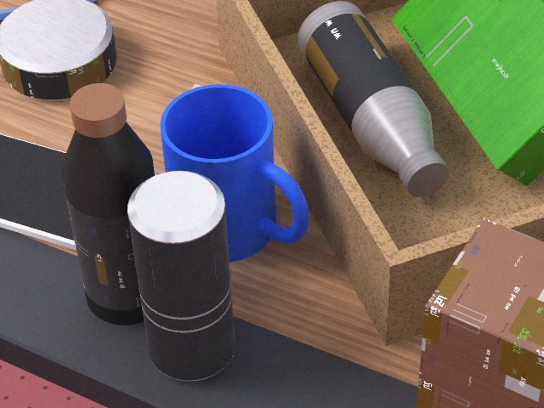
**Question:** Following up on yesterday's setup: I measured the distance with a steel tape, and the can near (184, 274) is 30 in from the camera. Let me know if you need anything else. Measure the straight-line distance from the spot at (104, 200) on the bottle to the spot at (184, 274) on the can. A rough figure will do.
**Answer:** 3 in

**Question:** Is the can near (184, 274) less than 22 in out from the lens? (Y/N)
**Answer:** N

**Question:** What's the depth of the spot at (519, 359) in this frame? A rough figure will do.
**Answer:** 26 in

